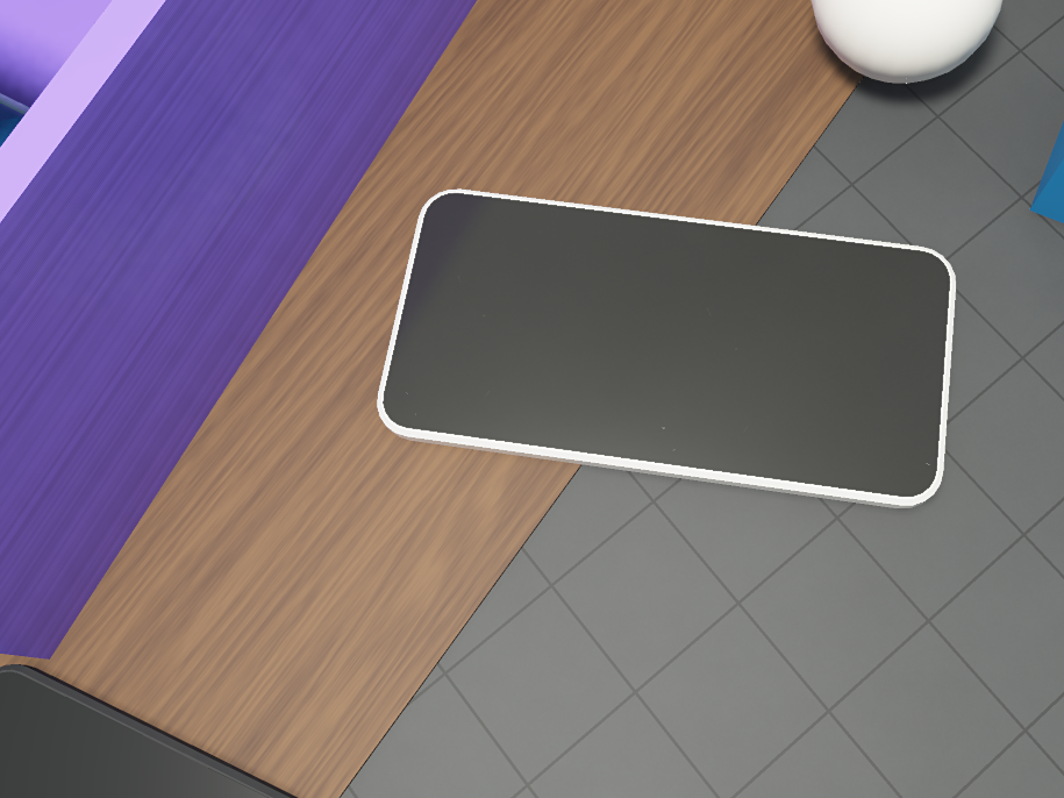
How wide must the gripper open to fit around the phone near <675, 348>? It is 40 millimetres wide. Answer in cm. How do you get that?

Real size = 4.0 cm, as given
There's nothing to calculate: the width is 4.0 cm.
